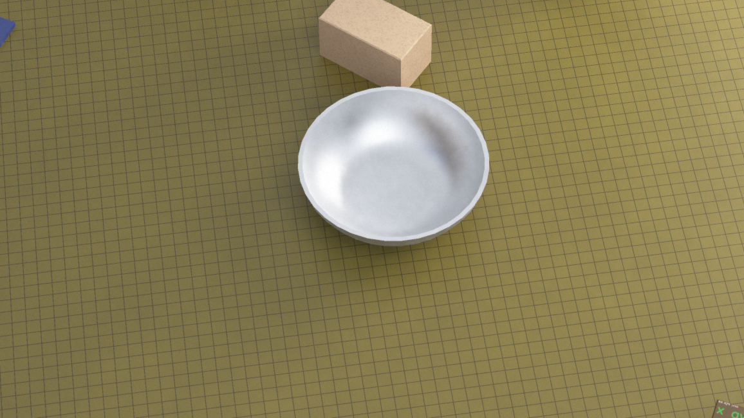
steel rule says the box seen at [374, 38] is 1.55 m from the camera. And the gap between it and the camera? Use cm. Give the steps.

Distance from the camera ≈ 155.0 cm (from the question)
So the depth is 155.0 cm.
